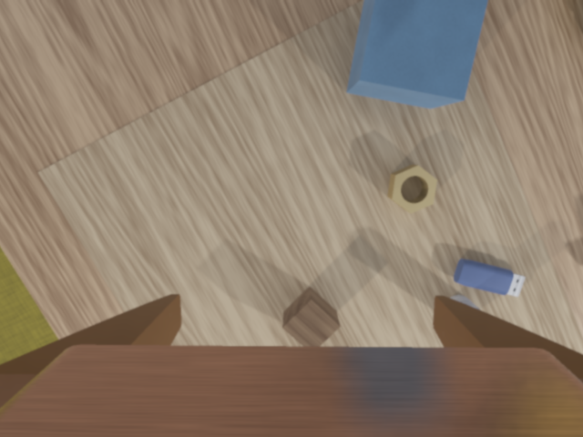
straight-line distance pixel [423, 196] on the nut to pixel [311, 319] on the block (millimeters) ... 103
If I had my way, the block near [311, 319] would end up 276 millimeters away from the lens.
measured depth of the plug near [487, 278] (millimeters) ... 270
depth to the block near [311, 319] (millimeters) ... 260
